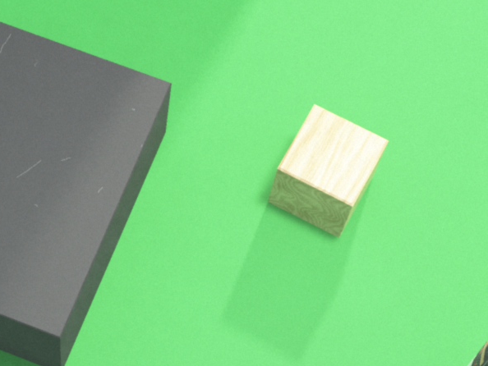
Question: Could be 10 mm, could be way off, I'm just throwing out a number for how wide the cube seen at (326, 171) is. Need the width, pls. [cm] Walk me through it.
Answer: Depth ≈ 105.2 cm
Endpoints: (288, 151), (365, 190)
Apparent size = sqrt((365 - 288)^2 + (190 - 151)^2) = 86 px
Focal length ≈ 1480 px
Actual size = depth * apparent size / focal length = 105.2 * 86 / 1480 = 6.1 cm
